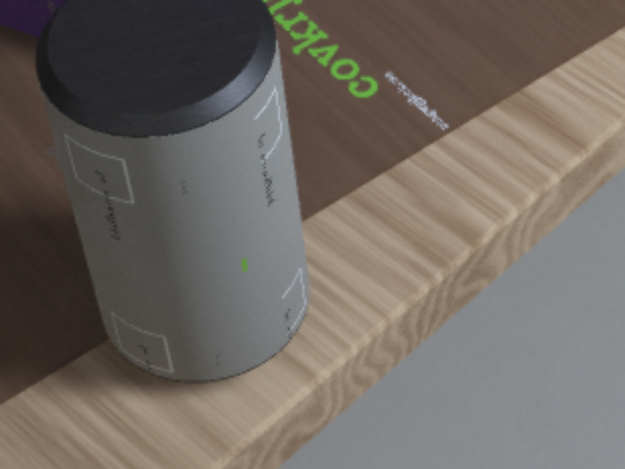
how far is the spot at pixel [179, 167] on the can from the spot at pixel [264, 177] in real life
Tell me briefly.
Estimated: 3.2 centimetres.
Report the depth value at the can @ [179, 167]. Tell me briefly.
It's roughly 53 centimetres from the lens.
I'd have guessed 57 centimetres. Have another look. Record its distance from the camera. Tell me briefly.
53 centimetres from the camera.
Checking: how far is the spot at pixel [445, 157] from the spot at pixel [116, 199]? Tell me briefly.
It's about 15.7 centimetres.
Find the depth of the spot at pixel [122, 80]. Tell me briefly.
That's 52.7 centimetres.
